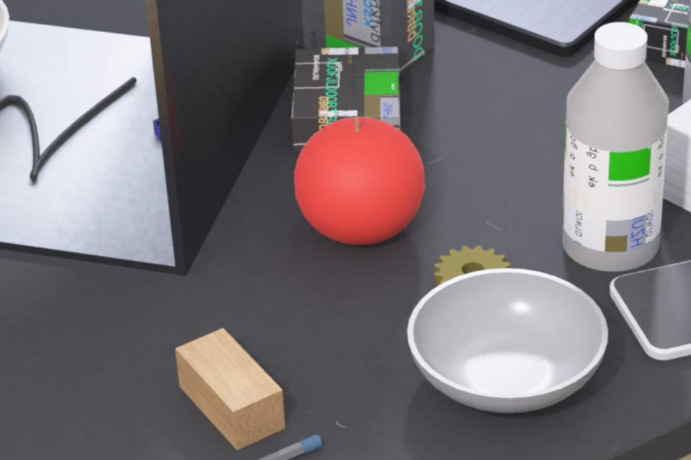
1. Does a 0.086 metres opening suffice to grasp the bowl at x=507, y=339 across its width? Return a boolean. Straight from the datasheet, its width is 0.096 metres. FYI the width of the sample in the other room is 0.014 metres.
false
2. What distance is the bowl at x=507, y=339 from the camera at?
around 1.063 metres
